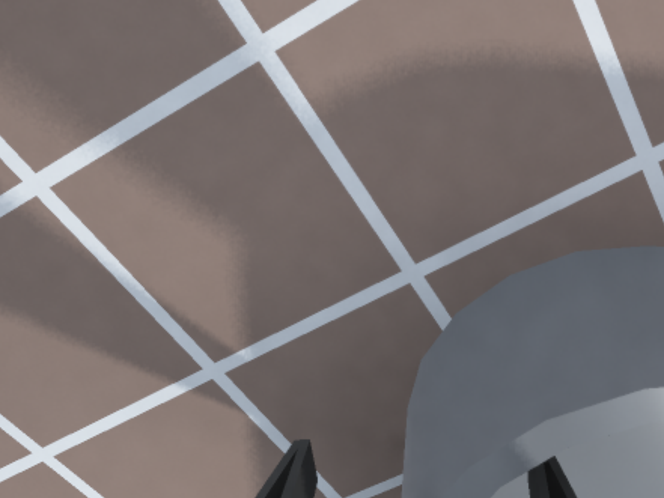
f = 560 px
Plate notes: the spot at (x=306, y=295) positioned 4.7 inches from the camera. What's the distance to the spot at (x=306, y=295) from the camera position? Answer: 4.7 inches.
